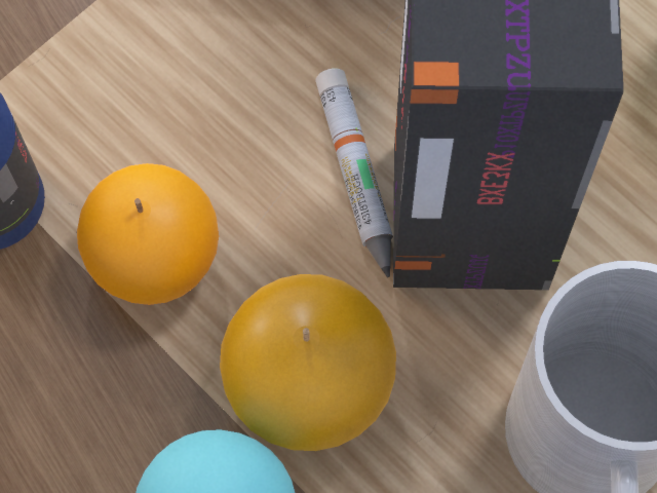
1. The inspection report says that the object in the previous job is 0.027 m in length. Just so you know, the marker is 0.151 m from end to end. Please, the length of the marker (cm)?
15.1 cm.
